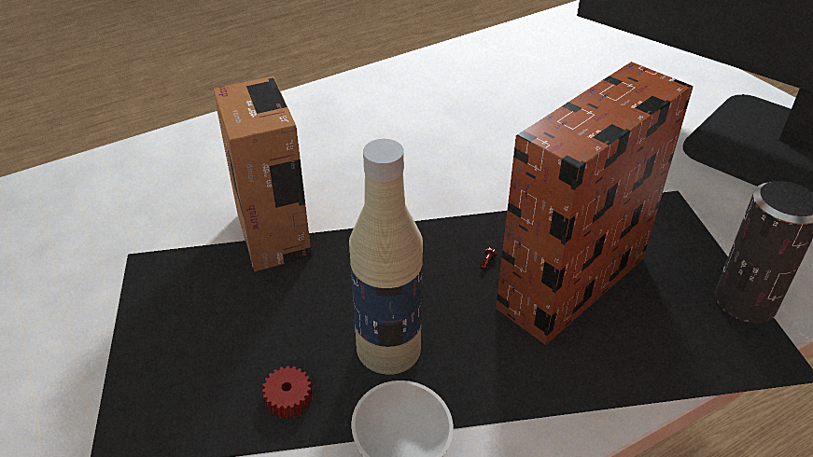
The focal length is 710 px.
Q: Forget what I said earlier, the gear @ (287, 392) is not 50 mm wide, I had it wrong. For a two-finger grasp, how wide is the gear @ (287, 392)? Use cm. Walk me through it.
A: Distance from the camera ≈ 61.1 cm
Endpoints: (263, 396), (311, 388)
Apparent size = sqrt((311 - 263)^2 + (396 - 388)^2) = 49 px
True size = distance from the camera * apparent size / focal length = 61.1 * 49 / 710 = 4.2 cm
